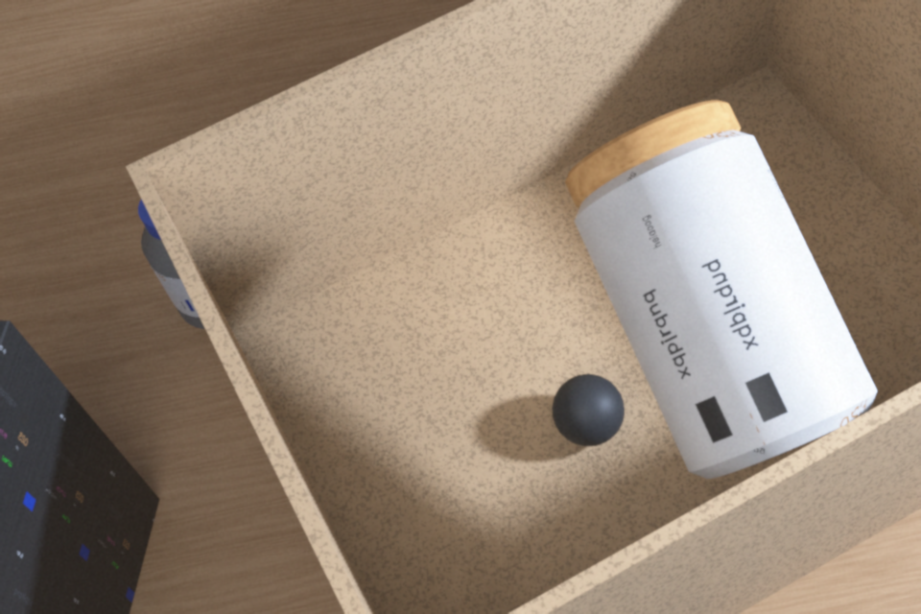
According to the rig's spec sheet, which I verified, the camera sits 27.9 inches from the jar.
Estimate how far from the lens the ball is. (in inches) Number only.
36.6
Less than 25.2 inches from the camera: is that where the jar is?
no
